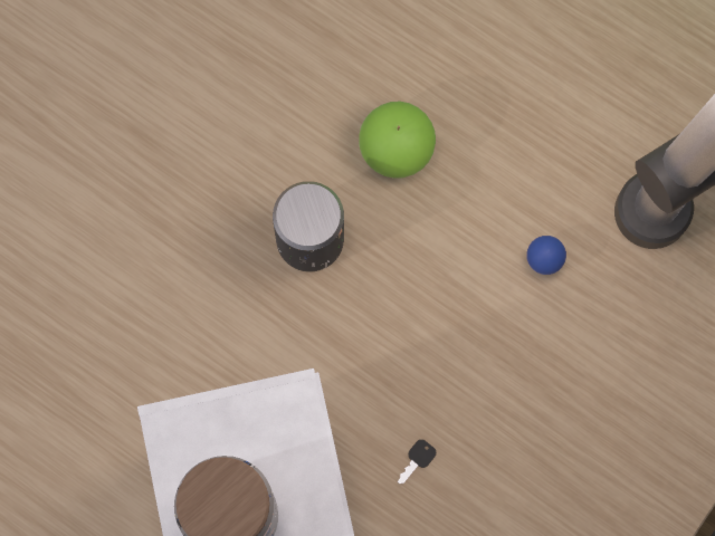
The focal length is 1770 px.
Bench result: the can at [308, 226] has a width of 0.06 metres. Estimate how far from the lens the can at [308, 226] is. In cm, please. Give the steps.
Real size = 6.0 cm (given)
Opposite edges: (274, 226), (343, 226)
Size in the image = 343 − 274 = 69 px
Distance from the camera = focal length × real size / size in the image = 1770 × 6.0 / 69 = 153.9 cm
